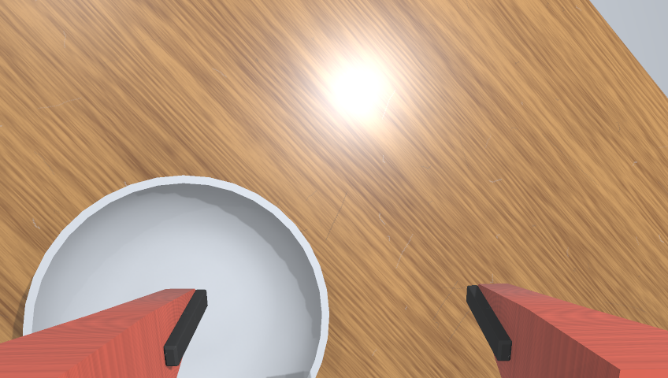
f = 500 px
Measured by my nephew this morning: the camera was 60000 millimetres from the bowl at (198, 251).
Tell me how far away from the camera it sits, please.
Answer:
It looks closer to 219 millimetres, so I'd double-check that 60000 millimetres.
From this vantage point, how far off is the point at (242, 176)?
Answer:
228 millimetres
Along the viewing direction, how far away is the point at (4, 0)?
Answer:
212 millimetres
